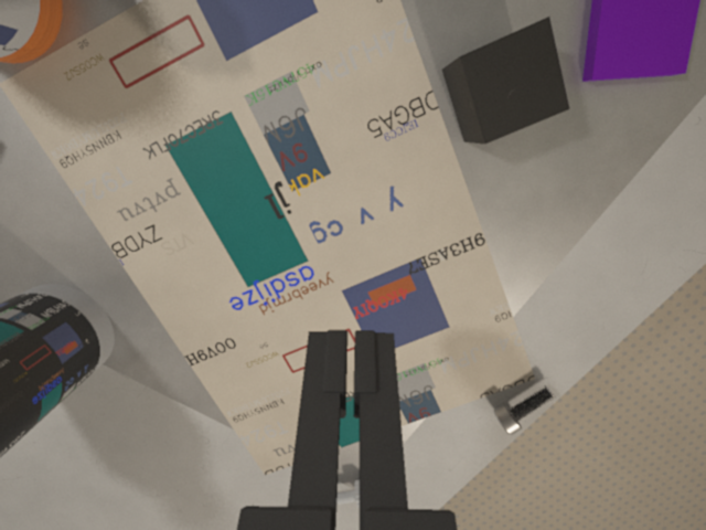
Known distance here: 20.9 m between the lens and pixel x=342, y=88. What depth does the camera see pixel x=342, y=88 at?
About 20.9 cm, going by the photo. Is 20.9 m a typo?
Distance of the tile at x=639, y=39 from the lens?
19.2 cm
